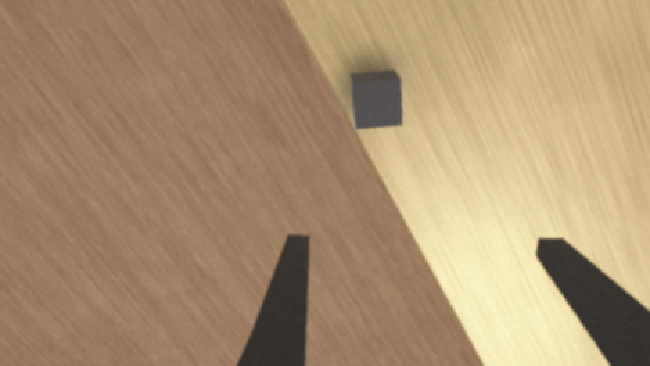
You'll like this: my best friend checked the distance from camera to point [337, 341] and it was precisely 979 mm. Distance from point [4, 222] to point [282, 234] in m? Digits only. 0.474
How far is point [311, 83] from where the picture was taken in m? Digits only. 0.785
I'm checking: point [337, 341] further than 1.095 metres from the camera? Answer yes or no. No.
